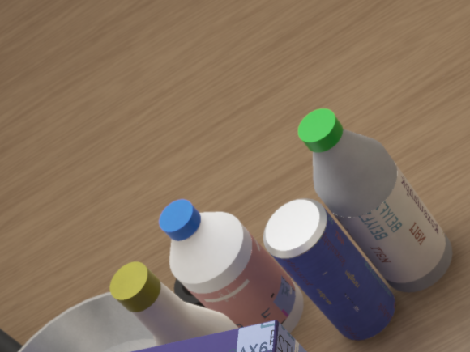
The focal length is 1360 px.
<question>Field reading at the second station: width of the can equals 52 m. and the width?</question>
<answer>It looks closer to 52mm, so I'd double-check that 52 m.</answer>
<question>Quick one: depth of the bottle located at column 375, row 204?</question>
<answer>~1012mm</answer>
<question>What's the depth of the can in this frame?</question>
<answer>~1019mm</answer>
